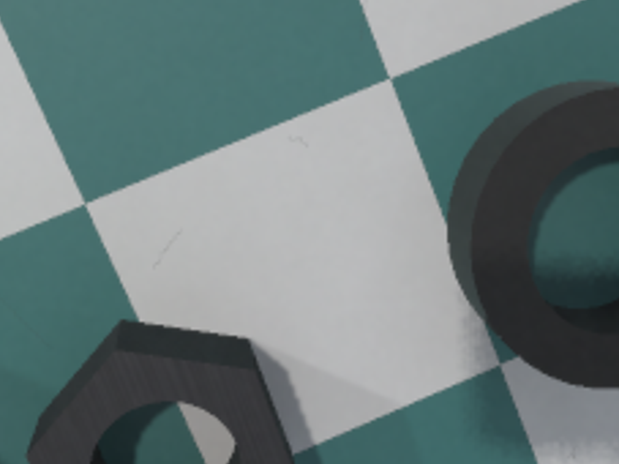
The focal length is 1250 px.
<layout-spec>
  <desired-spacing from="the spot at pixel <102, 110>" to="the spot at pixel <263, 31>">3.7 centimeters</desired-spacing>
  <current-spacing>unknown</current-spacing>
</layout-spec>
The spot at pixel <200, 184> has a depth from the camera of 21.6 centimeters.
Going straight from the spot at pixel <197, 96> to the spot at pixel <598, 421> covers 9.5 centimeters.
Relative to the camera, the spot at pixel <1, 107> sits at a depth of 21.1 centimeters.
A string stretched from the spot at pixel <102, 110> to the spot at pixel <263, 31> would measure 3 centimeters.
